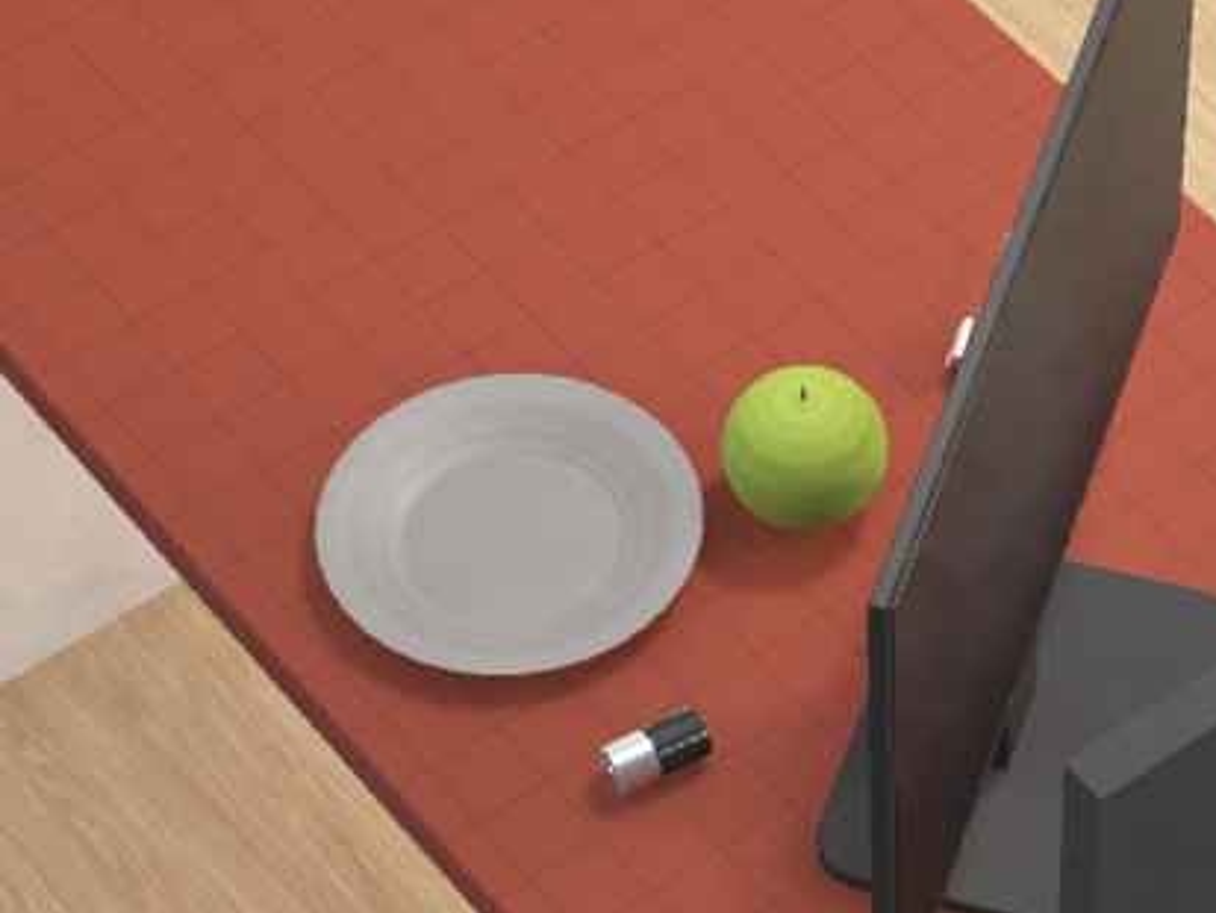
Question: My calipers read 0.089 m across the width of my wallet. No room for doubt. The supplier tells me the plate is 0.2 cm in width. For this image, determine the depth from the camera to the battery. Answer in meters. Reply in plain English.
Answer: About 2.36 m.

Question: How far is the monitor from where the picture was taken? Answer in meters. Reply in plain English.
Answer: Roughly 2.18 m.

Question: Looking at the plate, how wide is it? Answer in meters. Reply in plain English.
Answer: About 0.2 m, going by the photo. Is 0.2 cm a typo?

